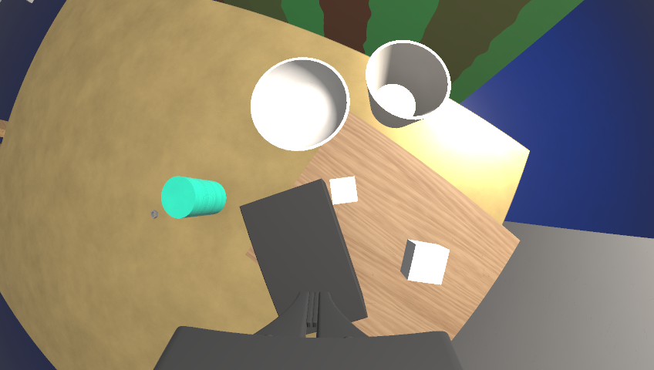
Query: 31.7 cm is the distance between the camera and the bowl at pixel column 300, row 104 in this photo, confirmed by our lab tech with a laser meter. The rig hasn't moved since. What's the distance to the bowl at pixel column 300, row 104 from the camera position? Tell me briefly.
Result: Based on your figure, 31.7 cm.
